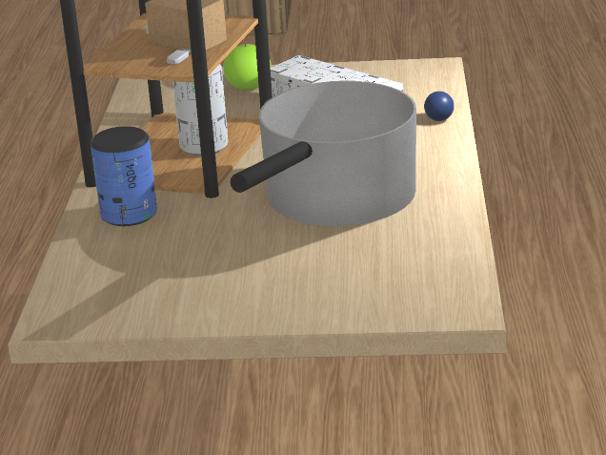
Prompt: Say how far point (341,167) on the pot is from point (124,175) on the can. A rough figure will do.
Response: 0.3 m

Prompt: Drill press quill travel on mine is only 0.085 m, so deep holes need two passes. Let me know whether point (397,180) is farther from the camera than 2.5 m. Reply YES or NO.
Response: NO

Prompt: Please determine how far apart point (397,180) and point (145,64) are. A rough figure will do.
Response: 0.4 m

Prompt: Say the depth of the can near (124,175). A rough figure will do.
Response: 1.8 m

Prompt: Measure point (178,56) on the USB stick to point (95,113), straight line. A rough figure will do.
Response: 2.4 m

